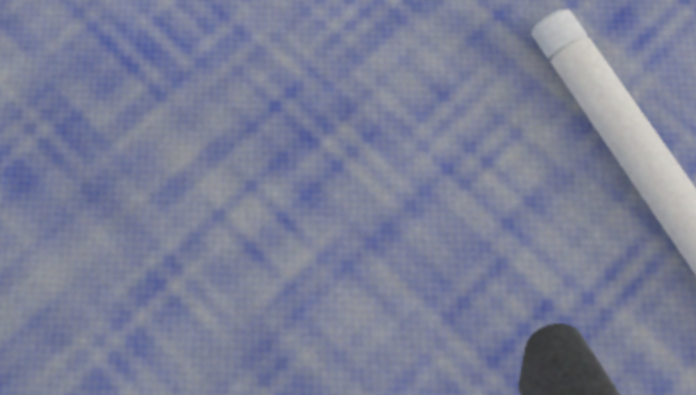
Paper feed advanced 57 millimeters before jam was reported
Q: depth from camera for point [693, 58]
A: About 258 millimeters.
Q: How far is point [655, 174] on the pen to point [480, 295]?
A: Around 51 millimeters.
